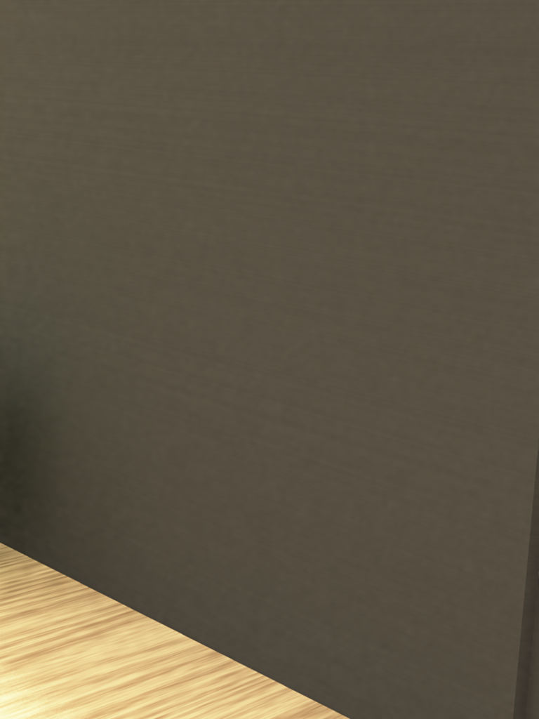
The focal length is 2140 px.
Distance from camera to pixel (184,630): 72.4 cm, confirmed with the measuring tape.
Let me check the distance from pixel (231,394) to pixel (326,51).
11.9 cm
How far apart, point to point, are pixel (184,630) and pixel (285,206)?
15.3 cm
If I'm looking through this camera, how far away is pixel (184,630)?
72.4 cm
